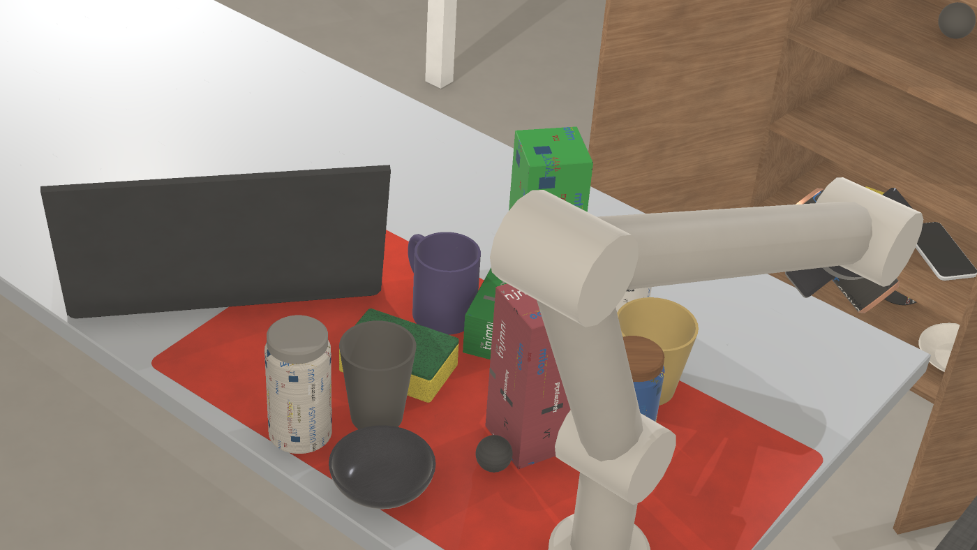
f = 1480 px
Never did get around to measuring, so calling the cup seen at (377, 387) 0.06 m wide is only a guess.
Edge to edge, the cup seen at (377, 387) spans 0.07 m.
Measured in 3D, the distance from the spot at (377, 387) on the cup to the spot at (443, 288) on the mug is 0.18 m.
